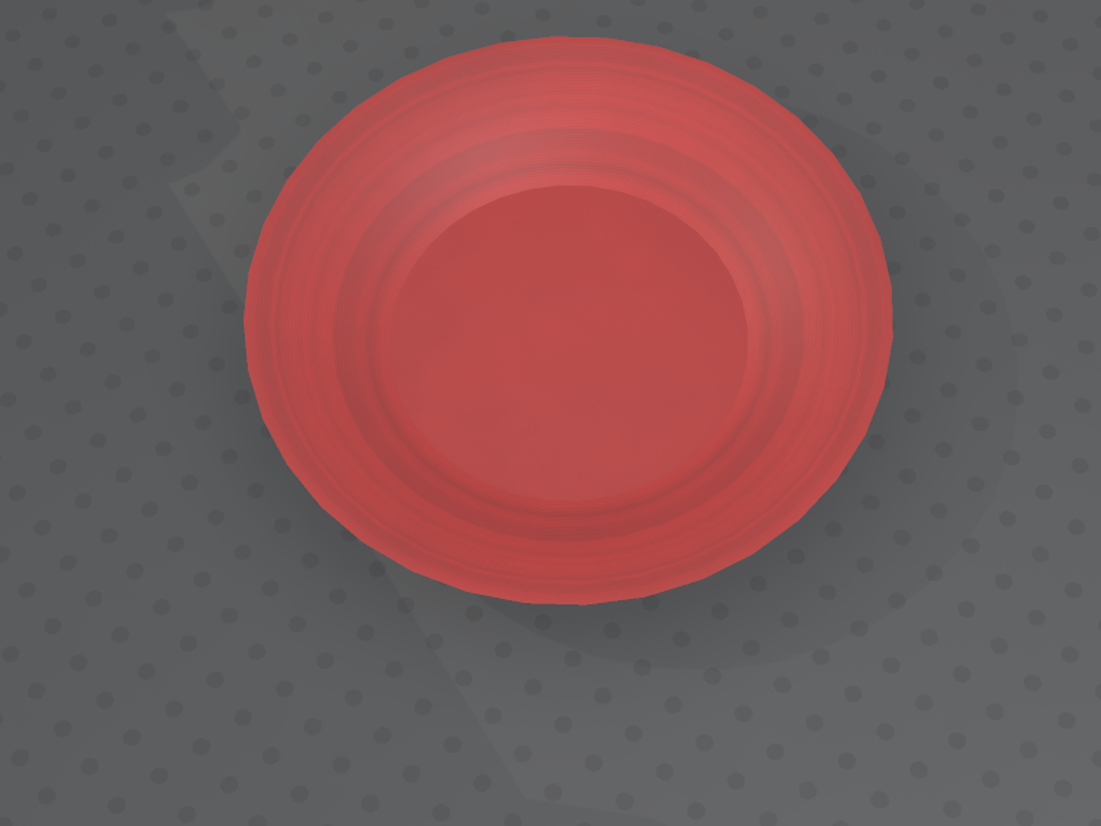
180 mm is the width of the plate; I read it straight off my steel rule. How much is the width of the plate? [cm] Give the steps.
Actual size ≈ 18.0 cm, as given
There's nothing to calculate: the width is 18.0 cm.
